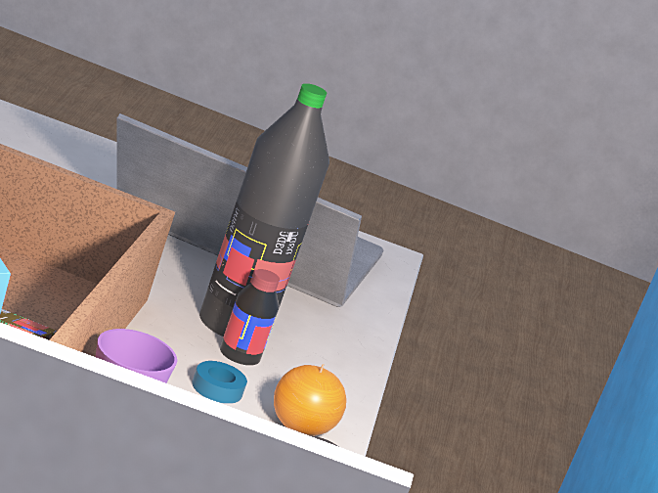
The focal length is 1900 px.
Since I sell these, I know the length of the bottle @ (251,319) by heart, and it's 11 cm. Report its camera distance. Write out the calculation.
True size = 11.0 cm (given)
Edge pixels: (238, 362), (268, 270)
Apparent size = sqrt((268 - 238)^2 + (362 - 270)^2) = 97 px
Distance = focal length * true size / apparent size = 1900 * 11.0 / 97 = 215.5 cm
